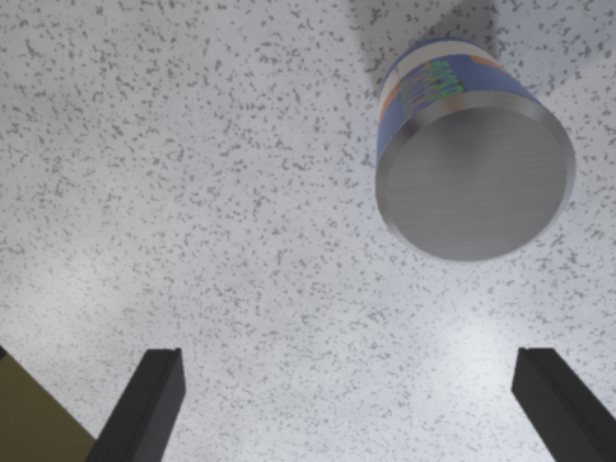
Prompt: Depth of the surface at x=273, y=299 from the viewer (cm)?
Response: 35.3 centimeters

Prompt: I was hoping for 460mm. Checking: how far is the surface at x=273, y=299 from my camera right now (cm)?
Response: 35.3 centimeters

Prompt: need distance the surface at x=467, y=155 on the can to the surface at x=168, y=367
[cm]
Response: 11.1 centimeters

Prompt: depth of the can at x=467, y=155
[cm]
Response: 14.7 centimeters

